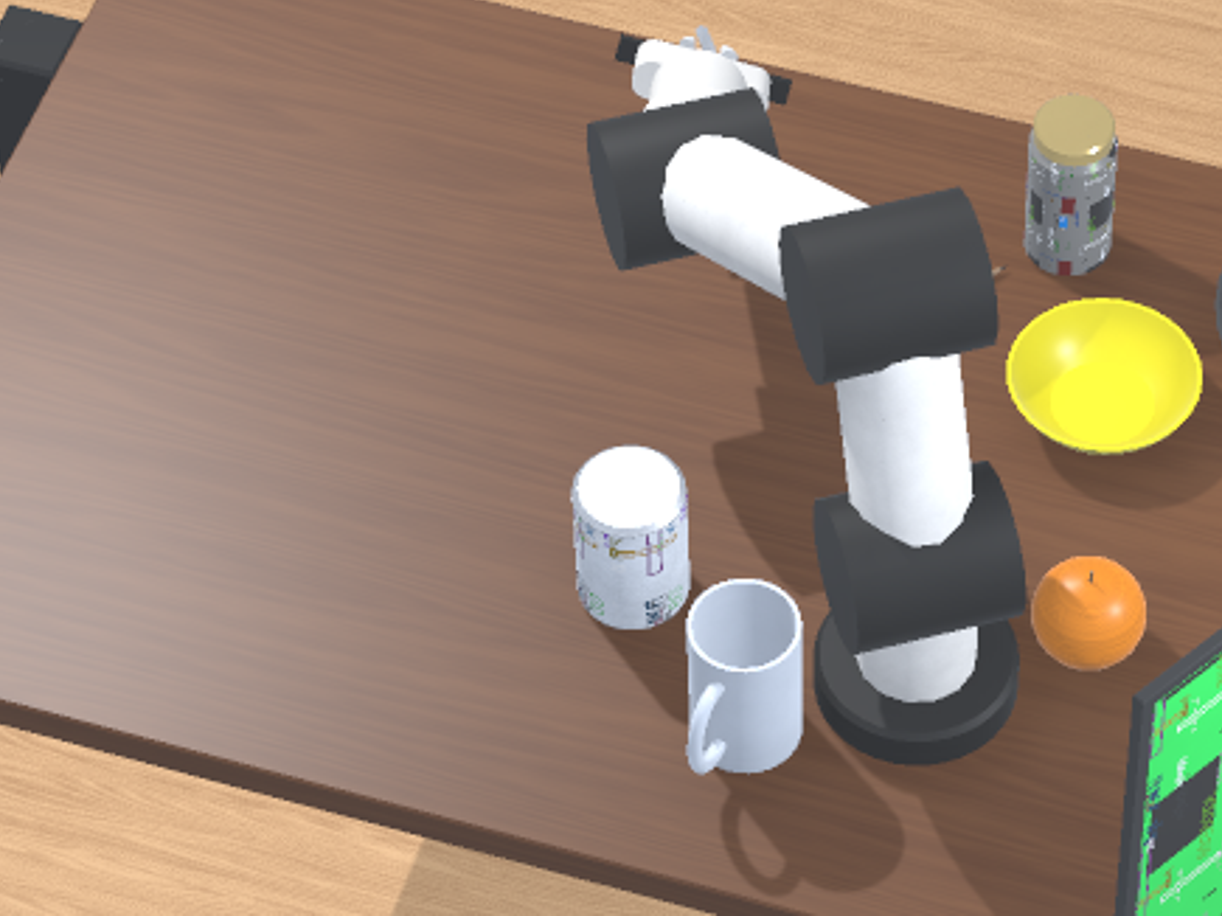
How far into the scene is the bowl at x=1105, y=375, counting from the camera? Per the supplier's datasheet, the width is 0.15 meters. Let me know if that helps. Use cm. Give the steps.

Actual span = 15.0 cm (given)
Edges: (1007, 376), (1200, 376)
Apparent span = 1200 - 1007 = 193 px
Focal length ≈ 4980 px
Depth = focal length · actual span / apparent span = 4980 · 15.0 / 193 = 387.0 cm
